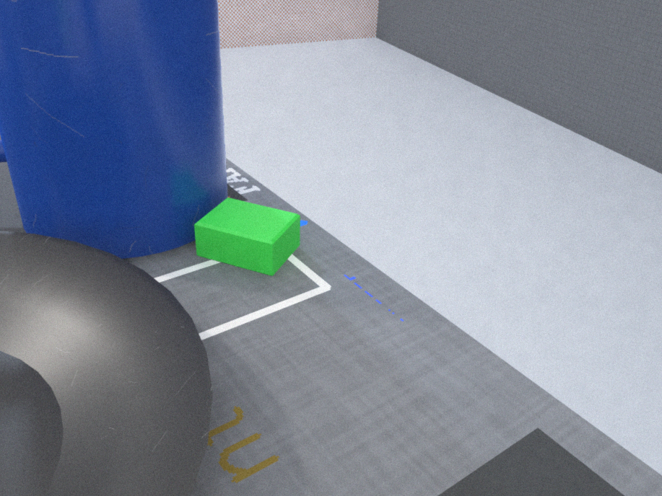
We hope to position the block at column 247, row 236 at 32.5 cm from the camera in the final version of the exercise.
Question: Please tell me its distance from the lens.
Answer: ~24.1 cm

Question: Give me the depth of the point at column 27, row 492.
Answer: ~15.4 cm

